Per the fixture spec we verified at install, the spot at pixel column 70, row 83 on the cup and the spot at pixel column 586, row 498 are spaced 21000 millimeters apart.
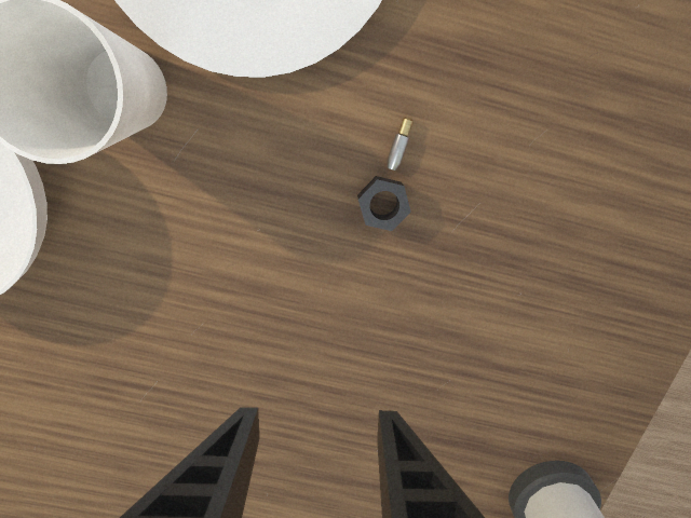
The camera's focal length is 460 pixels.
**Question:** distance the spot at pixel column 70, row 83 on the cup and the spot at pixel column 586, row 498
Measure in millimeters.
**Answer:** I think there's been a mix-up: it looks like 582 millimeters, not 21000 millimeters.

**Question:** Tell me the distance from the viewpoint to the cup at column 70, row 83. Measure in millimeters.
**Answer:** Roughly 344 millimeters

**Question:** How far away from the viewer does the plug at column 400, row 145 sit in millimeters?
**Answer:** Roughly 370 millimeters

